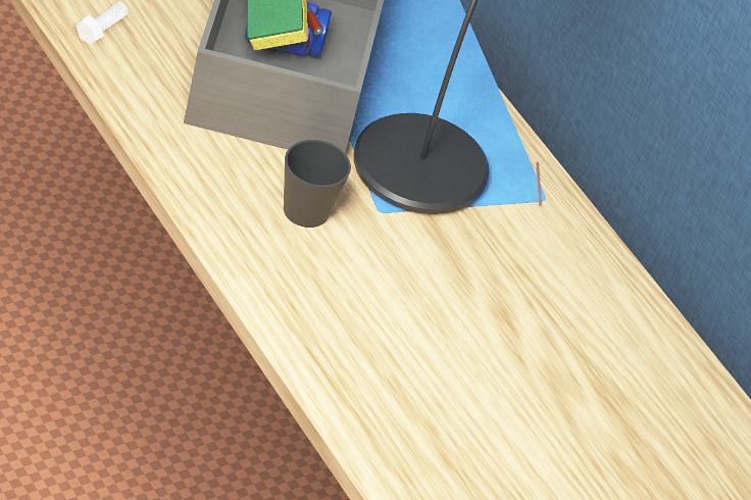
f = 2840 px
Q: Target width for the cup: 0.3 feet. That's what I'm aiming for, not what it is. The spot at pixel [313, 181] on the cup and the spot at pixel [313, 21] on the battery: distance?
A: Roughly 0.7 feet.
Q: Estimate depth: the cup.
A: 11.2 feet.
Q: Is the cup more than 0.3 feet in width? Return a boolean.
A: false
